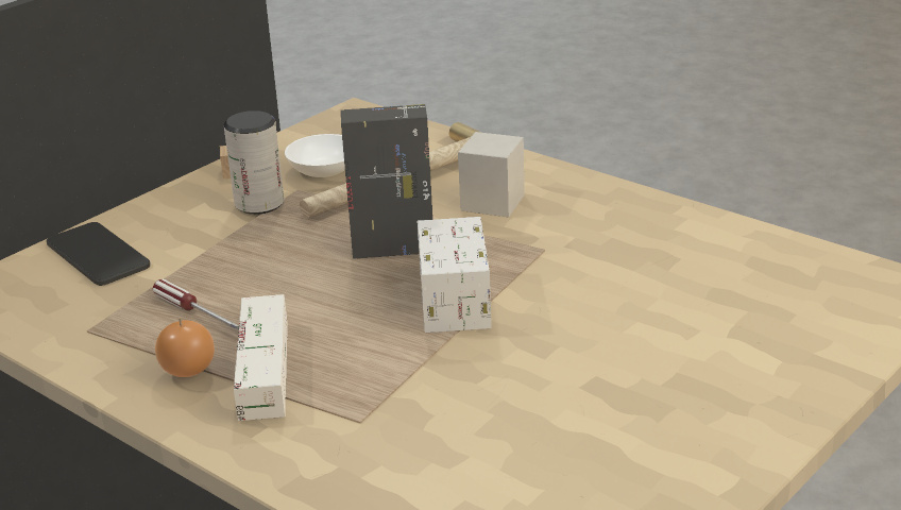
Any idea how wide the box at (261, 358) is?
The box at (261, 358) has a width of 0.05 m.

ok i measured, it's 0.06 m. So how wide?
The width of the box at (261, 358) is 0.06 m.

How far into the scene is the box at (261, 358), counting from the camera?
The camera depth at the box at (261, 358) is 1.62 m.

